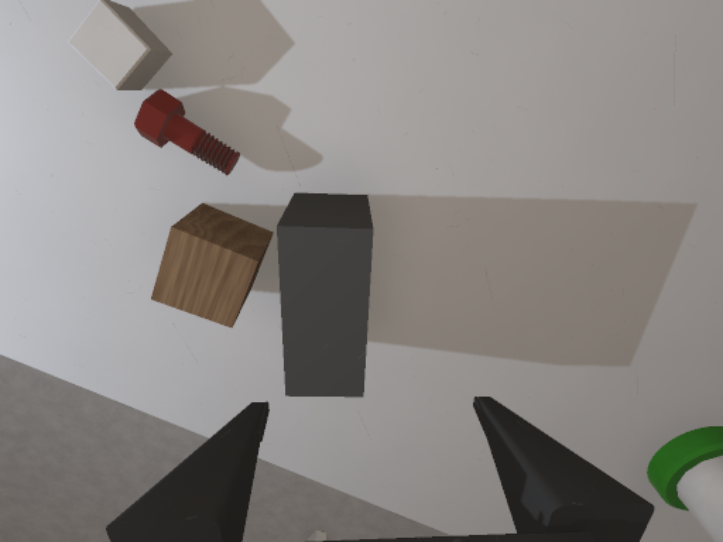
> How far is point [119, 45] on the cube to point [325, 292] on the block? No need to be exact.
roughly 0.15 m
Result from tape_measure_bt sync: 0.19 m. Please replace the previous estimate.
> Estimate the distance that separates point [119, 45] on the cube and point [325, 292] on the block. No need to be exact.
0.19 m
